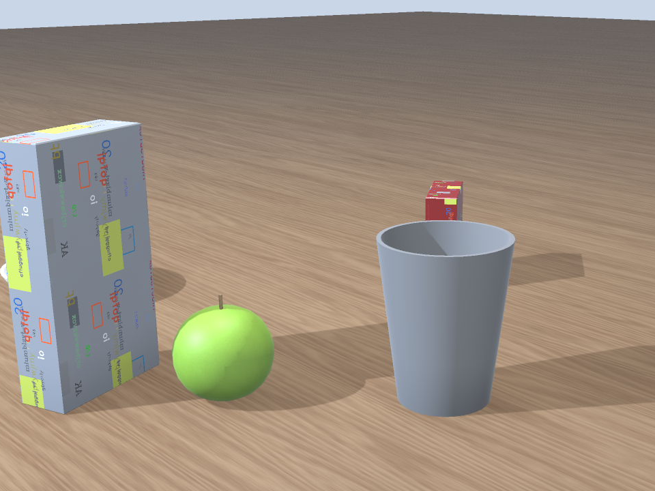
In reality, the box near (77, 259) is 4 inches wide.
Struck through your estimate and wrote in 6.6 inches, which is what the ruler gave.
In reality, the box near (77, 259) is 6.6 inches wide.
